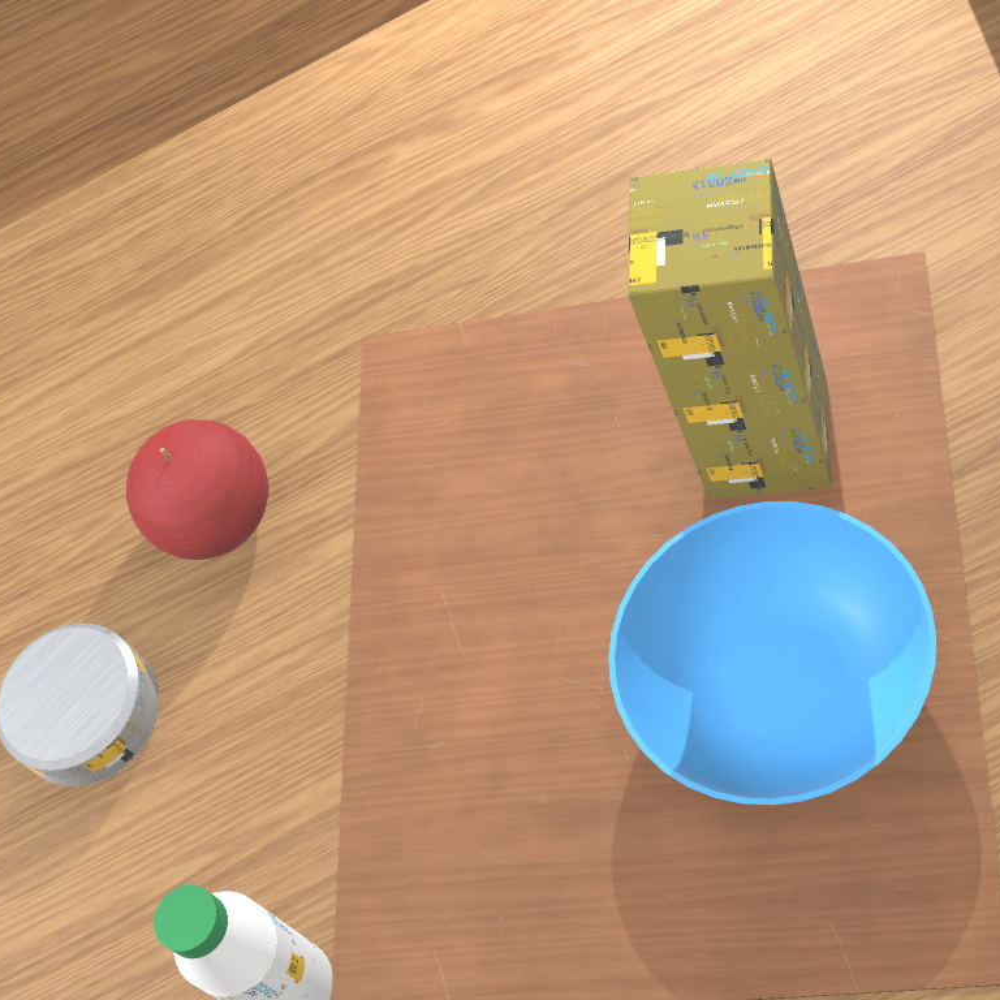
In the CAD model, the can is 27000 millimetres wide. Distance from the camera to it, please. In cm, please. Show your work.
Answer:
27000 millimetres can't be right, so I'll go by the picture.
Actual size ≈ 8.7 cm
Opposite edges: (18, 656), (136, 755)
Size in pixels = √((136 − 18)² + (755 − 656)²) = 154 px
Focal length ≈ 1890 px
Distance = focal length × actual size ÷ size in pixels = 1890 × 8.7 ÷ 154 = 106.8 cm
